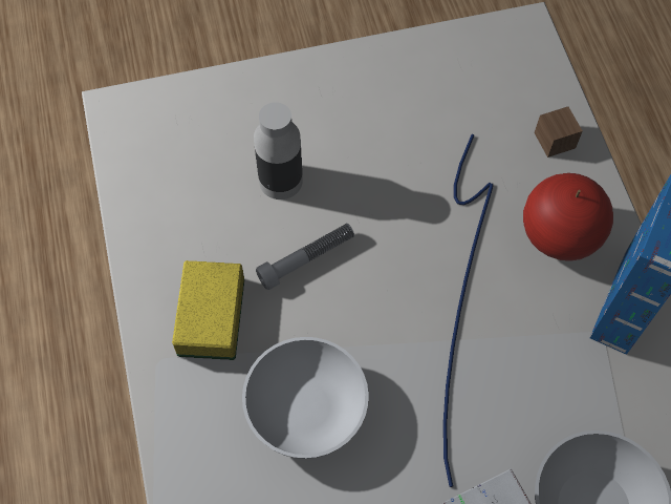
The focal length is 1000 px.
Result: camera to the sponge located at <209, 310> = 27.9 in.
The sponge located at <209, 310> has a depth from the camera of 27.9 in.
